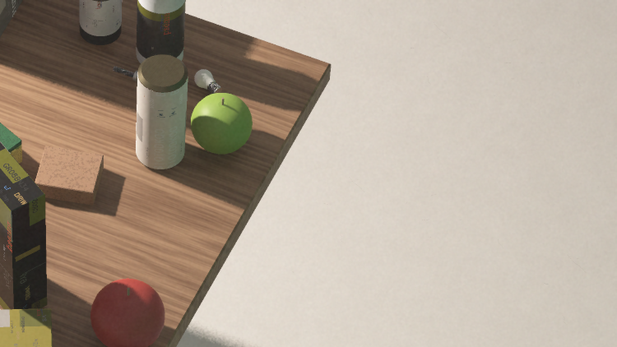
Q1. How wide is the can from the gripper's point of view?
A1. ~0.05 m.

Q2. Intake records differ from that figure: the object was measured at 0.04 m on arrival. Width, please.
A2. 0.04 m.

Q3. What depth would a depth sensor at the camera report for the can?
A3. ~2.29 m.

